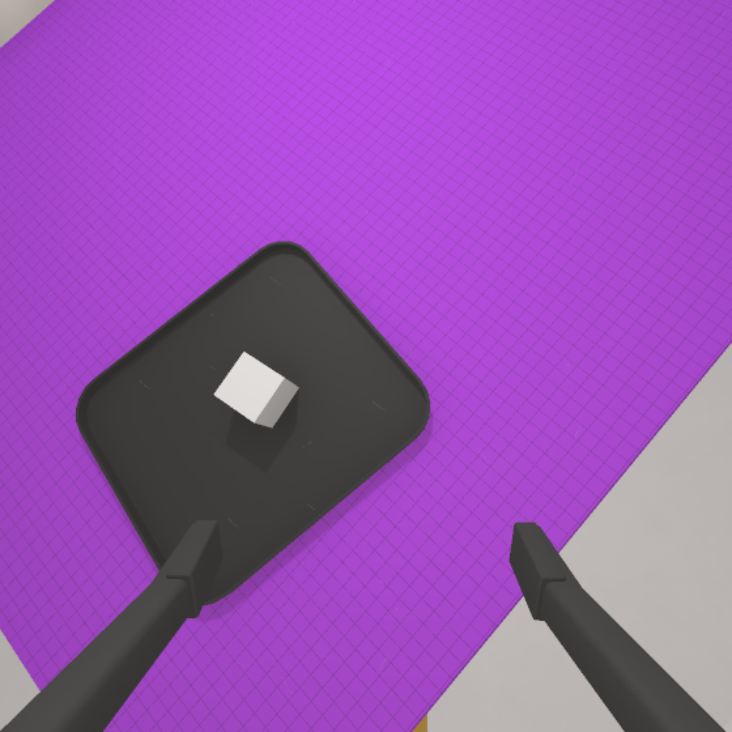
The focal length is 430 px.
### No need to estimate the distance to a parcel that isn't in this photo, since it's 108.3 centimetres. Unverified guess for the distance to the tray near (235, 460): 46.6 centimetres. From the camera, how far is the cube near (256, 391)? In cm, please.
Approx. 32.9 cm

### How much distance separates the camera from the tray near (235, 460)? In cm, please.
Approx. 36 cm

